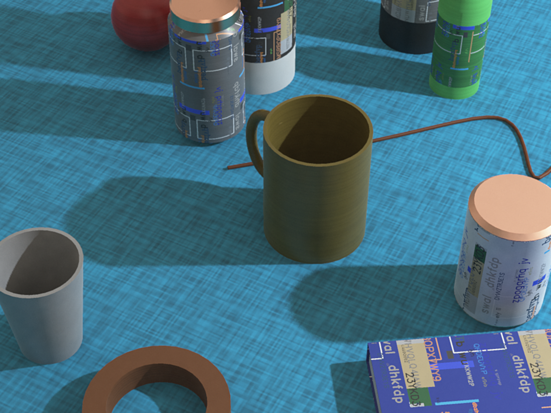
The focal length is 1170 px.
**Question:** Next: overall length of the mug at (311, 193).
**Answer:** The span of the mug at (311, 193) along its longest direction is 14.5 centimetres.

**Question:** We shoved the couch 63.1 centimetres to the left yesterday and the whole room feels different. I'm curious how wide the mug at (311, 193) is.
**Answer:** The mug at (311, 193) has a width of 9.2 centimetres.

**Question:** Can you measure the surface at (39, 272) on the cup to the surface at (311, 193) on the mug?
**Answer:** Measured point to point, the surface at (39, 272) on the cup and the surface at (311, 193) on the mug are 22.7 centimetres apart.

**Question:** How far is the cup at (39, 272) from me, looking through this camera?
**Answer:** The depth of the cup at (39, 272) is 93.6 centimetres.

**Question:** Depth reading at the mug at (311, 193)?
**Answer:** The depth of the mug at (311, 193) is 95.3 centimetres.

